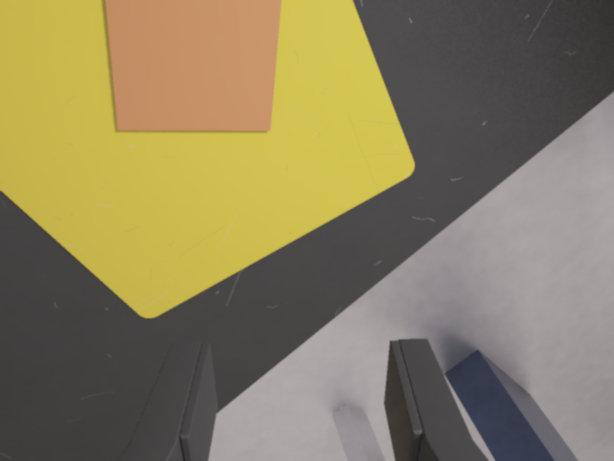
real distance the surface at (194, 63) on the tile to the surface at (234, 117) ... 4.5 cm
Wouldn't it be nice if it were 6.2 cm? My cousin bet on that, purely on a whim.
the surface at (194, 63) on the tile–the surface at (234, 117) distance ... 4.5 cm
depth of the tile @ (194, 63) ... 32.6 cm
